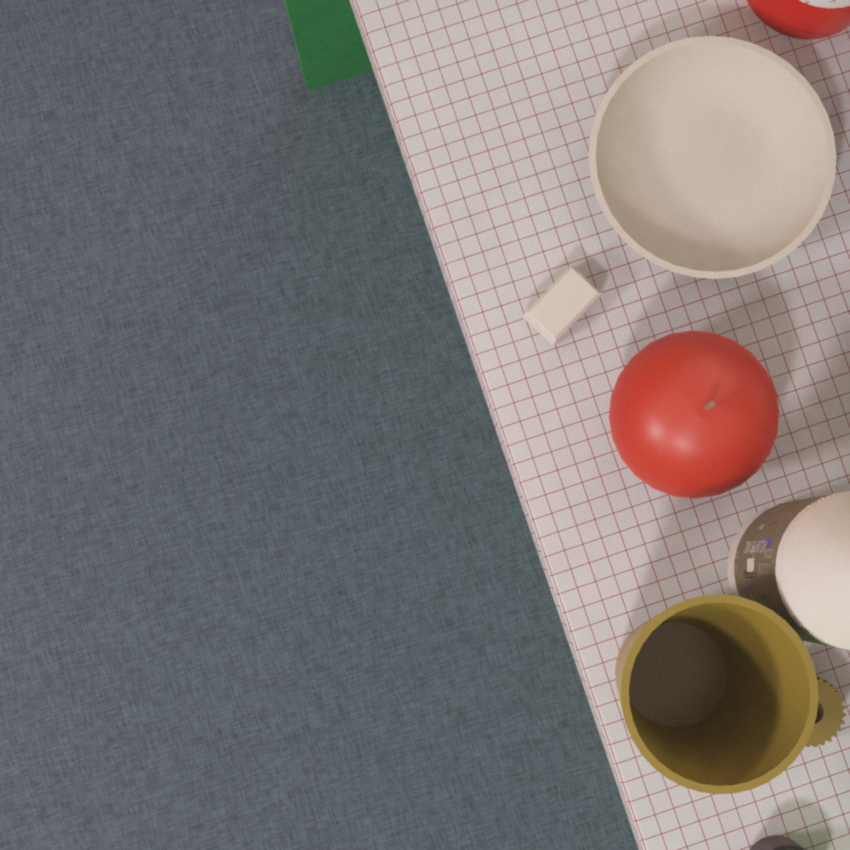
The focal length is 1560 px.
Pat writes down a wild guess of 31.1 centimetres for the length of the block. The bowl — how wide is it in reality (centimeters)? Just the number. 10.5
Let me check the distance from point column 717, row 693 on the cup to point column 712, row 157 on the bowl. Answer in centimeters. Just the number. 23.3
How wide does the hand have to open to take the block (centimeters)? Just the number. 1.9
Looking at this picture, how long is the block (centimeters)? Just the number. 3
